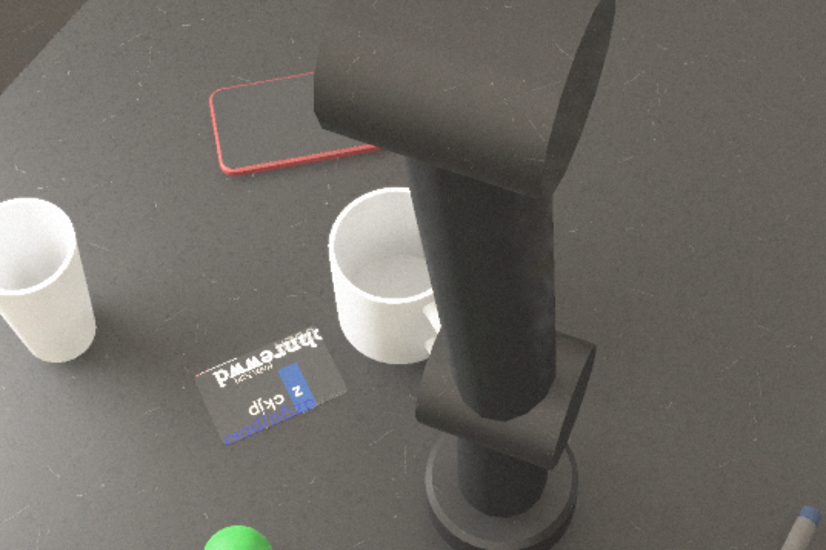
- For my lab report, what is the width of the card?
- 5 cm or so.
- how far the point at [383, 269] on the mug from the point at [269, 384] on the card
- Around 10.9 cm.
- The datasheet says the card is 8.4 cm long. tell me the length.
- Based on your figure, 8.4 cm.
